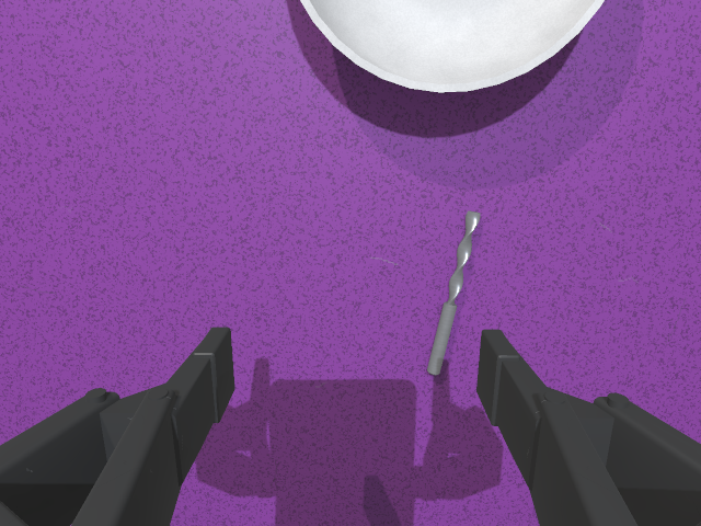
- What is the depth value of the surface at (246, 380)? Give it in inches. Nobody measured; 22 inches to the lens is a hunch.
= 9.9
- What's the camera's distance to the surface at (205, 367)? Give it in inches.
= 5.3
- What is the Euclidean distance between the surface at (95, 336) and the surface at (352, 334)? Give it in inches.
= 5.3
